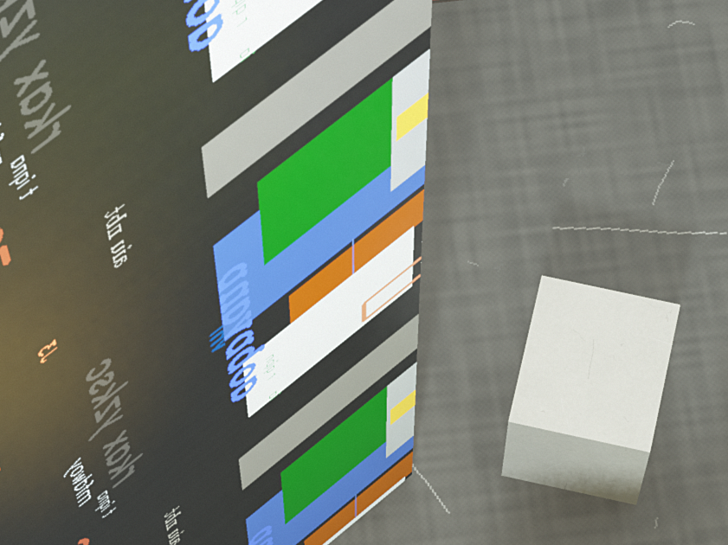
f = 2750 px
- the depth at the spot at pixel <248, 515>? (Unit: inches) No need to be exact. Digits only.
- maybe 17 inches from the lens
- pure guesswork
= 19
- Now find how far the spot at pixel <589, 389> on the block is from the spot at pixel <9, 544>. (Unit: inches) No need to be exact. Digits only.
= 6
